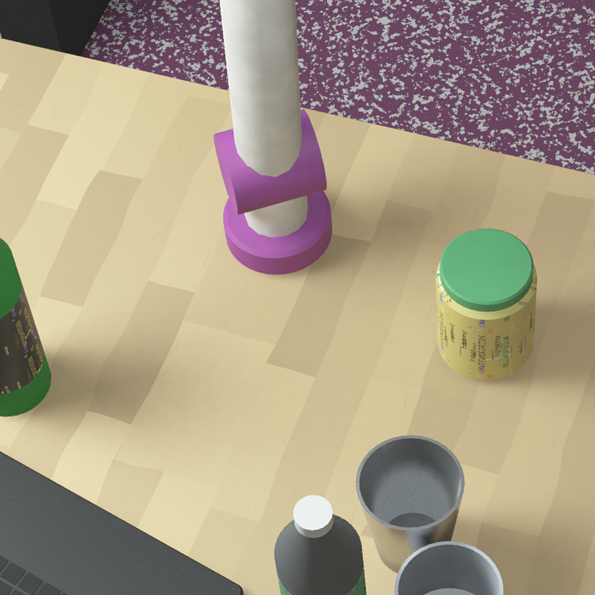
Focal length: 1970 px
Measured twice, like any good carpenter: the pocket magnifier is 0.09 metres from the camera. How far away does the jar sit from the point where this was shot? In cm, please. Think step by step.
Real size: about 8.7 cm
Endpoints: (436, 304), (535, 304)
Apparent size = 535 - 436 = 99 px
Distance = focal length * real size / apparent size = 1970 * 8.7 / 99 = 173.1 cm
